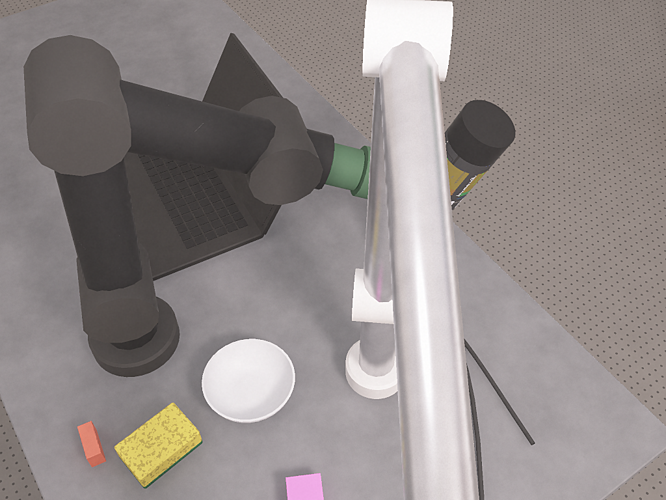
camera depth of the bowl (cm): 103.8
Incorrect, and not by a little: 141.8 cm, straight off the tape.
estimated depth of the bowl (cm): 141.8
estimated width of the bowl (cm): 17.8
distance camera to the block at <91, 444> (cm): 129.7
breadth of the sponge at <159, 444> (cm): 9.3
